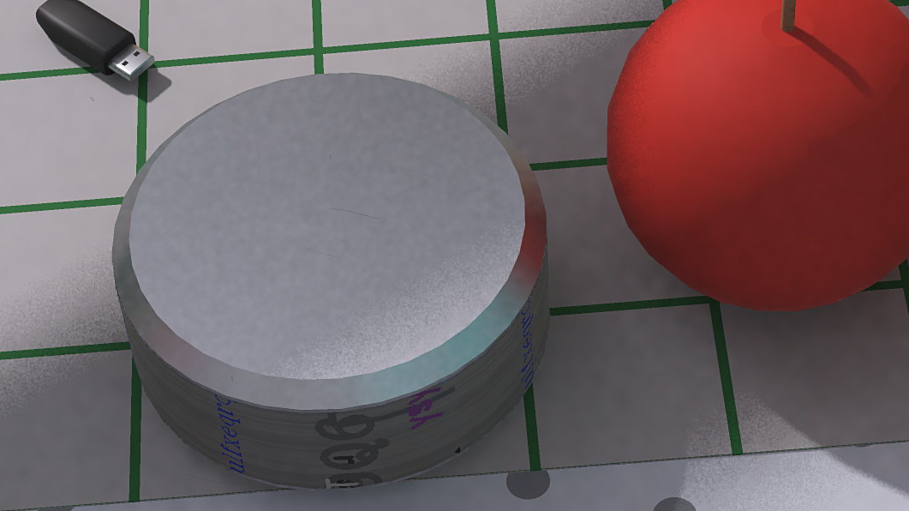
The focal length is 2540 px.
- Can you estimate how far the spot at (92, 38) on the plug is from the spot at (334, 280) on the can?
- roughly 11.3 cm
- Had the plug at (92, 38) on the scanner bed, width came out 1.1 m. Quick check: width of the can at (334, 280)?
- roughly 8.3 cm
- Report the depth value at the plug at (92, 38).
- roughly 56.5 cm
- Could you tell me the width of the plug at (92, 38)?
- That 1.1 m doesn't fit this picture. I'd estimate 1.1 cm.
